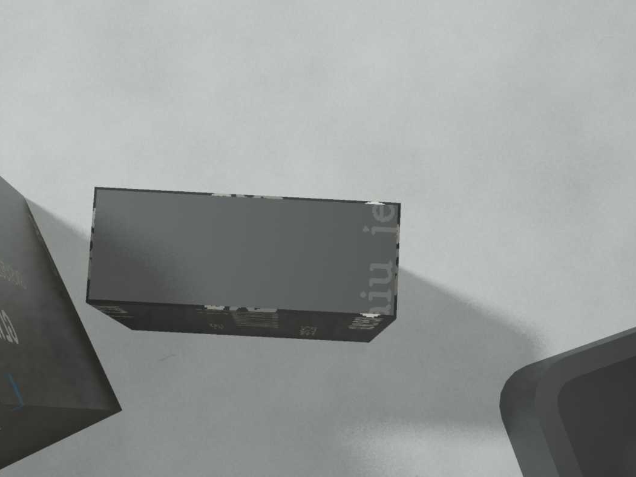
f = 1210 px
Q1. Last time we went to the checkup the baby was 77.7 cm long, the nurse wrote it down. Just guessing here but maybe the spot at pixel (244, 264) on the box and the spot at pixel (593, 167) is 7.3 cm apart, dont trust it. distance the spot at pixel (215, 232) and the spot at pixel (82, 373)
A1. I'd say 6.6 cm.

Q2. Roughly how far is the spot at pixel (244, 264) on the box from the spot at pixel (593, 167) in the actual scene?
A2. Somewhere around 15 cm.

